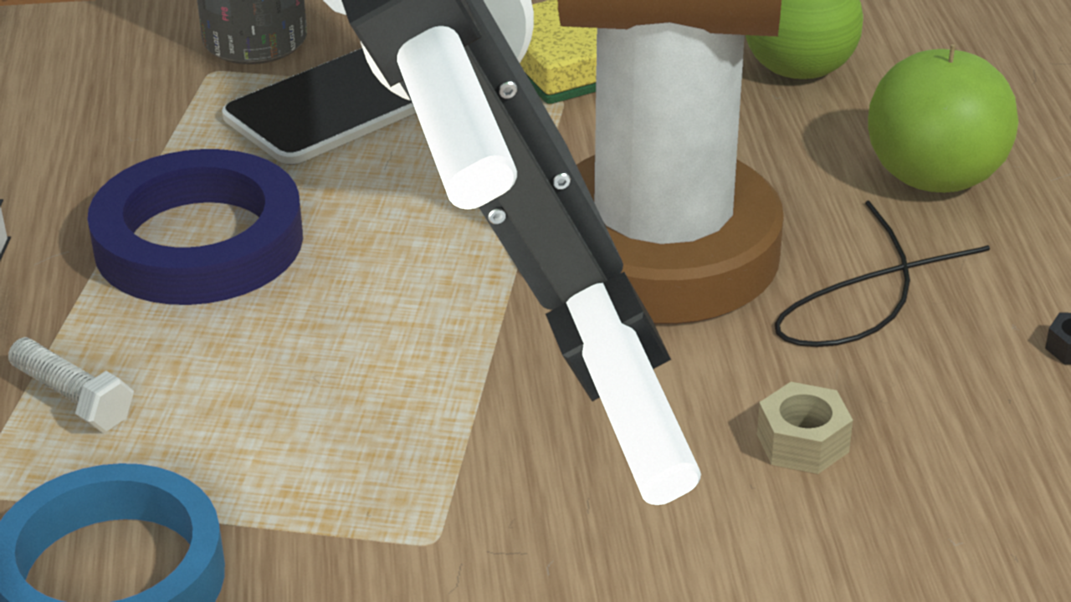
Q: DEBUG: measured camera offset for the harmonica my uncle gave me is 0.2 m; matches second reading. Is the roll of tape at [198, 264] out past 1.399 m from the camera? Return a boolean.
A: False
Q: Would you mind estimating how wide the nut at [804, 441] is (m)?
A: The span of the nut at [804, 441] from edge to edge is 0.043 m.
